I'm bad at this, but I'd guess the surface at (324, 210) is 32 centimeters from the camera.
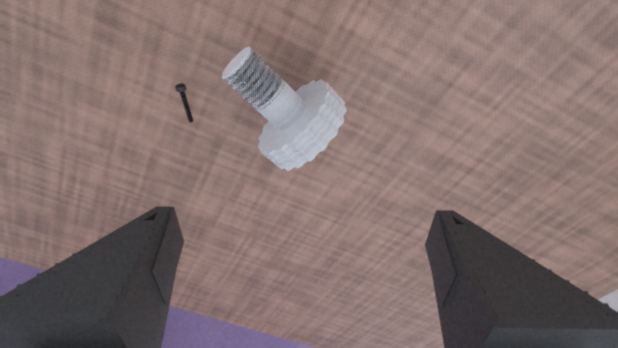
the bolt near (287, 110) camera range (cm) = 19.7
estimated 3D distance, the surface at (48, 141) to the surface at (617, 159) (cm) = 34.7
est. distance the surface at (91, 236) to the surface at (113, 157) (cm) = 9.4
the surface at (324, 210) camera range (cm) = 29
